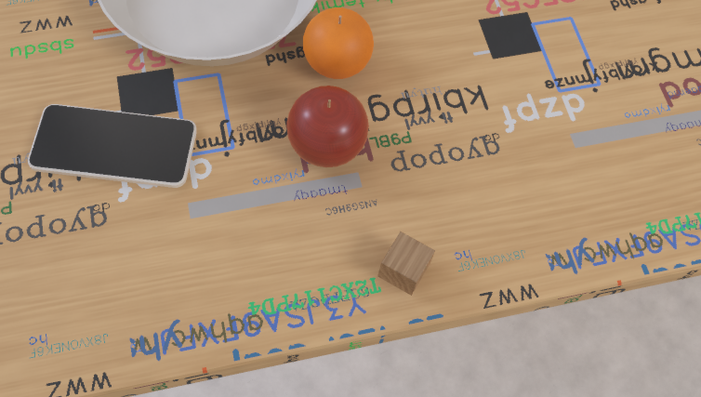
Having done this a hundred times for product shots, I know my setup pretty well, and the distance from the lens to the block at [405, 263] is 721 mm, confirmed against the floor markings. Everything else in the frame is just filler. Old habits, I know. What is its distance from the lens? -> The depth is 721 mm.
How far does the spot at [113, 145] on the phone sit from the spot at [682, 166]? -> It comes to 566 mm.
